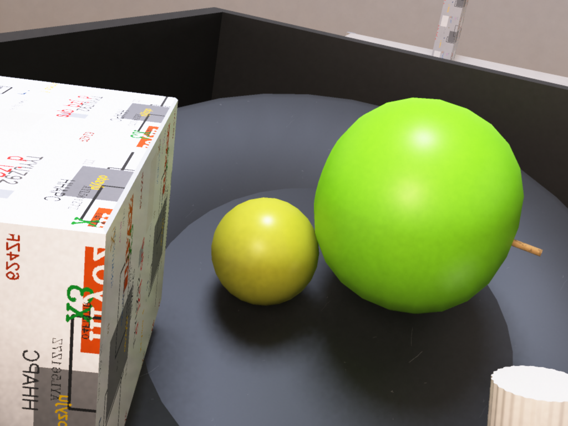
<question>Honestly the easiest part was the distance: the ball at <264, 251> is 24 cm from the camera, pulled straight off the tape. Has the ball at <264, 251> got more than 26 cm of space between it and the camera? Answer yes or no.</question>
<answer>no</answer>
